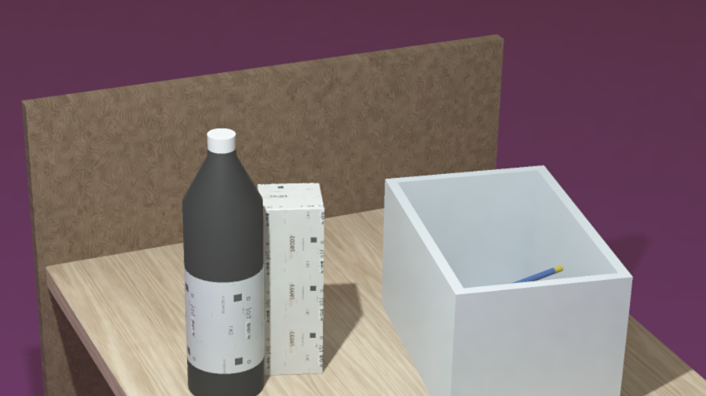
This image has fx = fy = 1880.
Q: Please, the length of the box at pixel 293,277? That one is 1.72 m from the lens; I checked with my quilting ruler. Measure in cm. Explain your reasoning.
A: Depth ≈ 172.0 cm (your figure)
Endpoints: (290, 184), (297, 373)
Apparent span = √((297 − 290)² + (373 − 184)²) = 189 px
Physical span = depth × apparent span ÷ focal length = 172.0 × 189 ÷ 1880 = 17.3 cm
